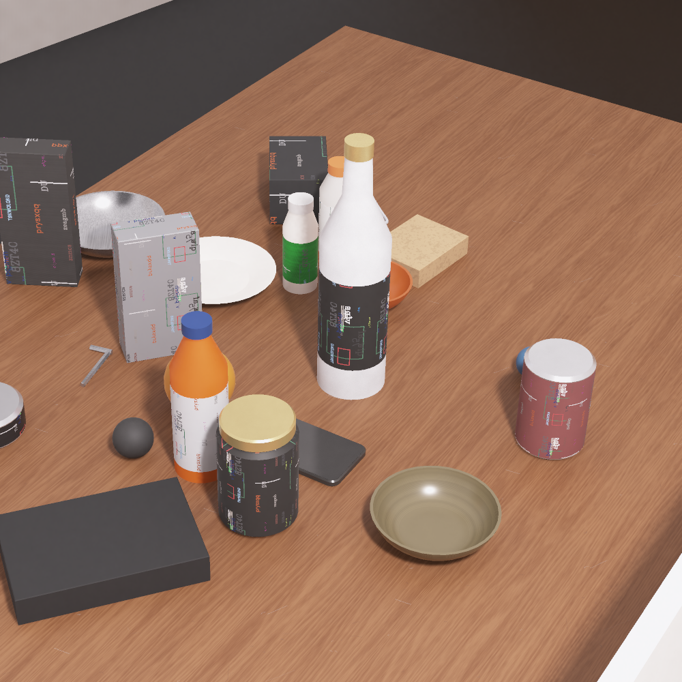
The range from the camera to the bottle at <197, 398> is 1.5 m.
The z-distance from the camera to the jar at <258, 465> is 1.4 m.
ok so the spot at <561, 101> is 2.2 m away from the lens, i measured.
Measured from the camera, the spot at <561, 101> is 2.2 m away.
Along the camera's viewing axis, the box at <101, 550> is 1.4 m out.
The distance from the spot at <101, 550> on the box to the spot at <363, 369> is 0.4 m.
